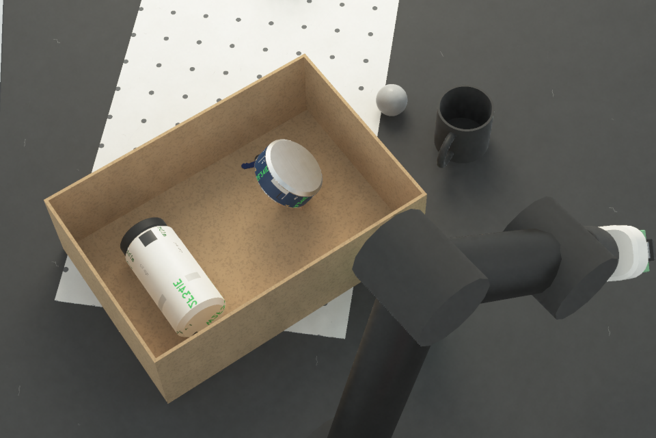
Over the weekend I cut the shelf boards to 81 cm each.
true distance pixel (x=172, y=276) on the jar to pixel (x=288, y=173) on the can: 19 cm
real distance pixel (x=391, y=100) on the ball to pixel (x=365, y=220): 17 cm
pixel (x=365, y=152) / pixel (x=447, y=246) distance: 59 cm
